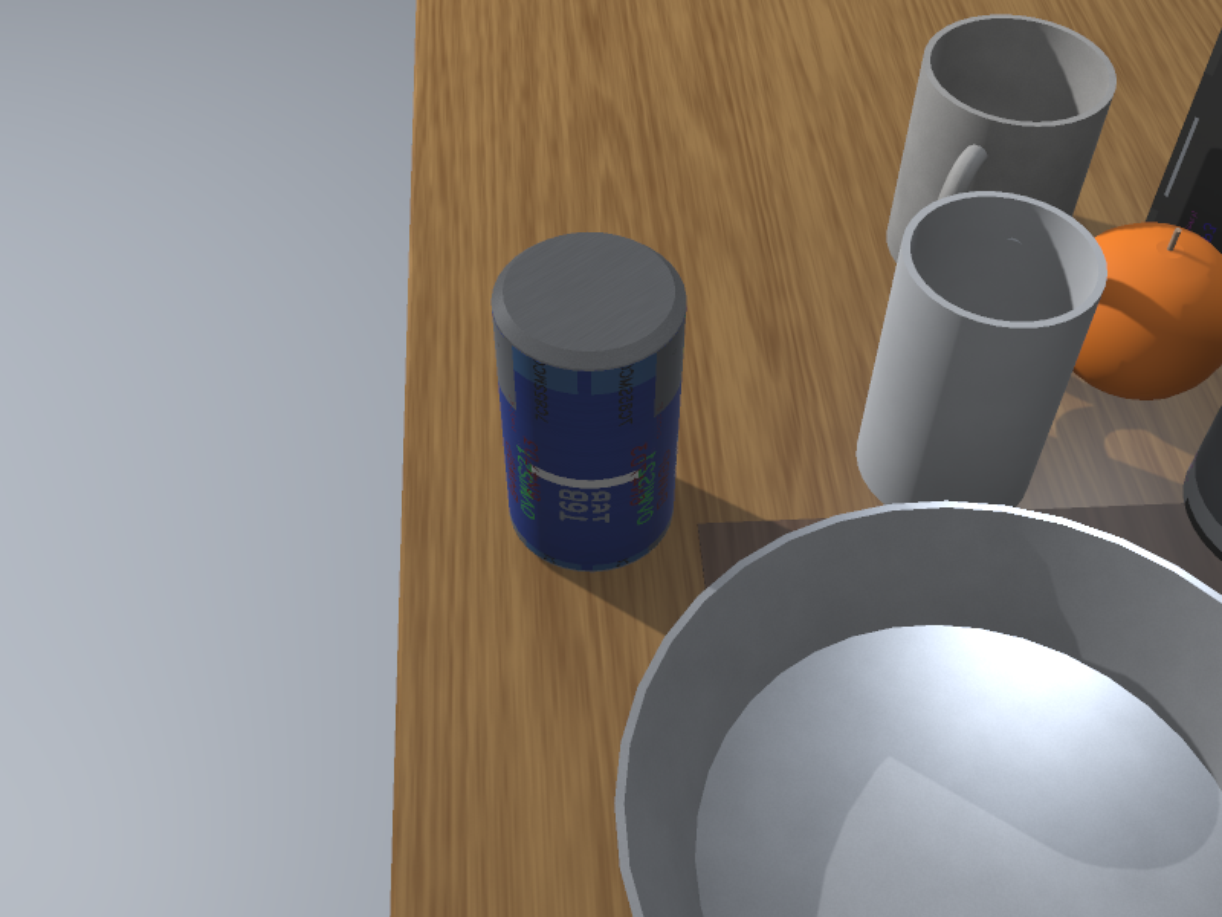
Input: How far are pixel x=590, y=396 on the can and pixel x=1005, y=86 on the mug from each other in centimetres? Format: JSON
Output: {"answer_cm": 30.2}
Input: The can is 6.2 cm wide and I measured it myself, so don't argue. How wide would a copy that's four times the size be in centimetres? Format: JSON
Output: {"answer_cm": 24.8}
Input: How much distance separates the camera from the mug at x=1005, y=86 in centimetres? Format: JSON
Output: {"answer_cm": 62.8}
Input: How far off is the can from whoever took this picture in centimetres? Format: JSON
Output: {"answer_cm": 44.9}
